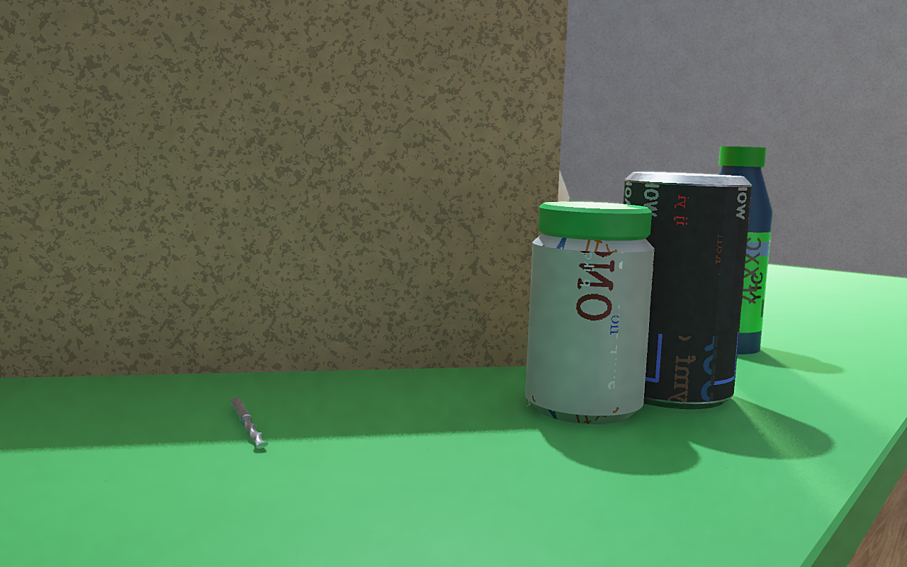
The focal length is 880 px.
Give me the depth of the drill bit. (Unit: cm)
40.2
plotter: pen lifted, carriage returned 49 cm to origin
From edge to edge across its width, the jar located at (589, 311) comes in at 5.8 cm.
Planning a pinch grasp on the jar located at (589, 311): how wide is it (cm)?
5.8
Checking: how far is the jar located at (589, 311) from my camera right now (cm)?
41.5
